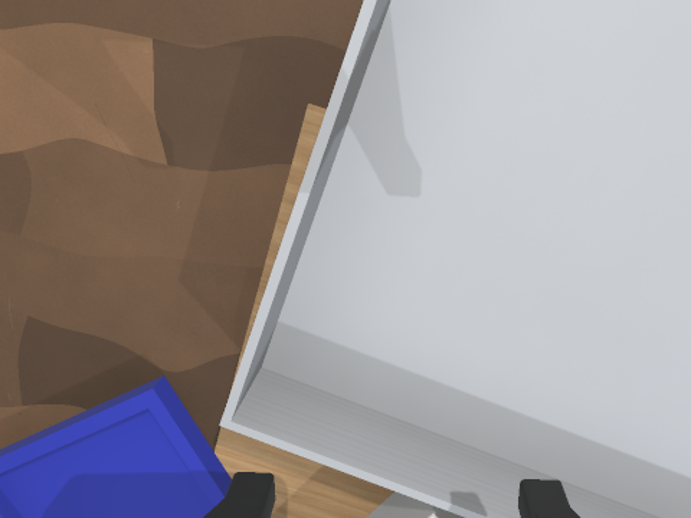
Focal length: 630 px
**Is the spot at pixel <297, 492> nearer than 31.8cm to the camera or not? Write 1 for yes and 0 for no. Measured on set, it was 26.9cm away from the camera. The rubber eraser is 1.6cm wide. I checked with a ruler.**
1.

